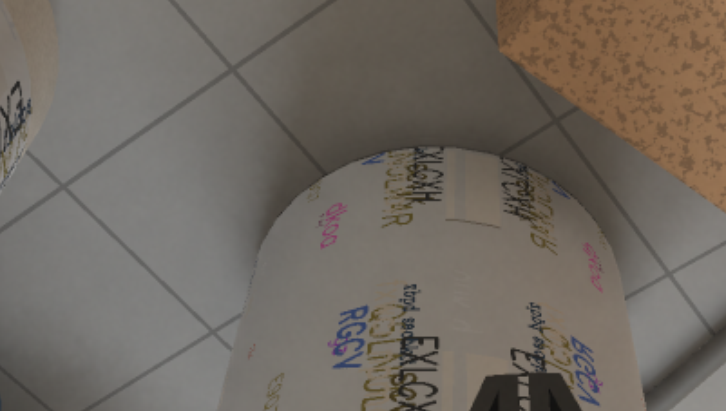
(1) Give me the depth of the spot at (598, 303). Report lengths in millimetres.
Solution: 179
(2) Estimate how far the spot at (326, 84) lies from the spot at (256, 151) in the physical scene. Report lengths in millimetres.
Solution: 18
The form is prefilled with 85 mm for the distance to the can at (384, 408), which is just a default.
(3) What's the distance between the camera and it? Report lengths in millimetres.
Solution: 144
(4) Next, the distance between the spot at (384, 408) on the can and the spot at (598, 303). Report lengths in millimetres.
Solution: 48
